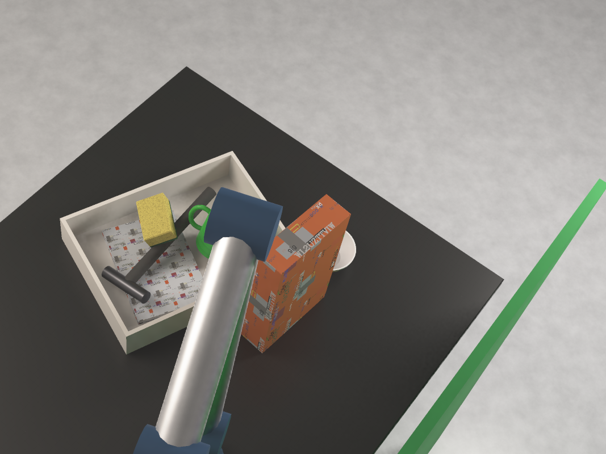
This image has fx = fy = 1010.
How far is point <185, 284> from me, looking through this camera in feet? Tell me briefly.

6.7 feet.

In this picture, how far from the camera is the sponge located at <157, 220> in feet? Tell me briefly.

Roughly 6.6 feet.

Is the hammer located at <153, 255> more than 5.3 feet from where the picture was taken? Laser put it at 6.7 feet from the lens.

yep

